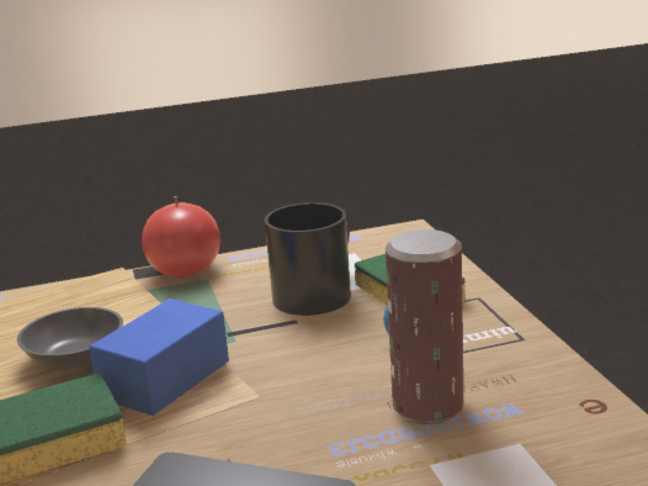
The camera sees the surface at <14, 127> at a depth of 5.034 m.
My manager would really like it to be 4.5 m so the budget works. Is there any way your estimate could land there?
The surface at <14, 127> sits 5.034 m from the camera.
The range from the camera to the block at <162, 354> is 0.723 m.
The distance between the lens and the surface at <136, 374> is 0.719 m.
